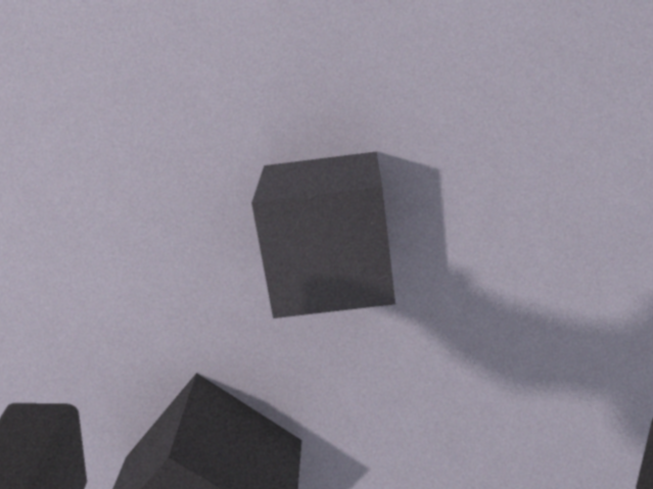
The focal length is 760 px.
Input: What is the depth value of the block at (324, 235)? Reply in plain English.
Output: 16.2 cm or so.
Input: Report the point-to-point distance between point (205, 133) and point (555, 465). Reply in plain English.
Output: Estimated: 13.6 cm.
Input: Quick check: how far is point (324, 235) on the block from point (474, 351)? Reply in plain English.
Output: Straight line: 6.6 cm.
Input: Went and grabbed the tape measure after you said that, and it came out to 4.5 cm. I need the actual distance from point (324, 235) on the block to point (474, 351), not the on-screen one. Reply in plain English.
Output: According to the information above, 4.5 cm.
